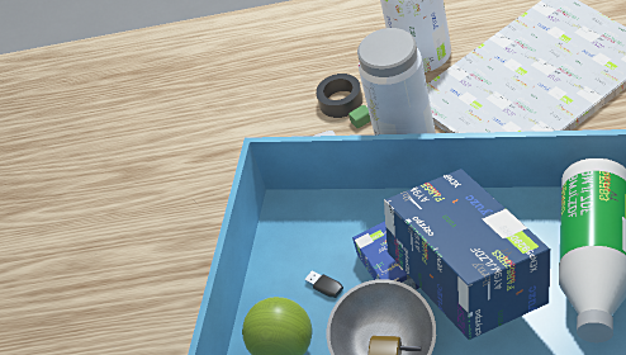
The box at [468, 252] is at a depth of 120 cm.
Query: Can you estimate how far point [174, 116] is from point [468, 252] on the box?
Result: Around 54.2 cm.
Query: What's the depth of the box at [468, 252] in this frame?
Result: 120 cm.
